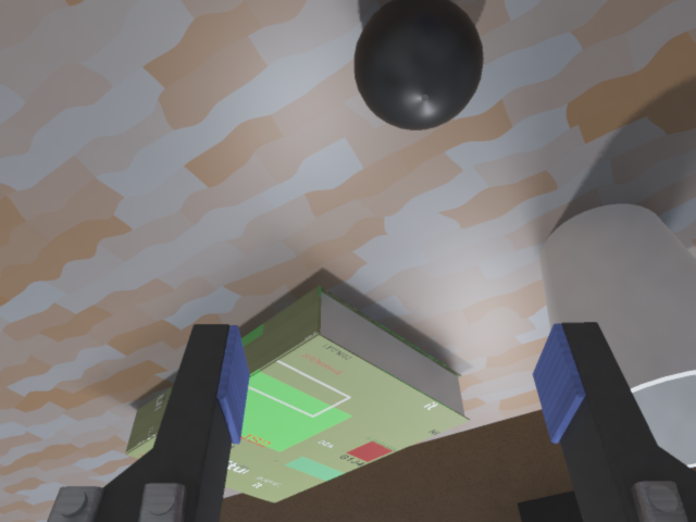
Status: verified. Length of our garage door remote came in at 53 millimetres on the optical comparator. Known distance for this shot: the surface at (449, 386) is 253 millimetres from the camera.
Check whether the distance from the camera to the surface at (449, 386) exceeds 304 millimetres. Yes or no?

no

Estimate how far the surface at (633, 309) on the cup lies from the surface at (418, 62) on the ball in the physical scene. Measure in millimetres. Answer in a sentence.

The distance from the surface at (418, 62) on the ball to the surface at (633, 309) on the cup is 92 millimetres.

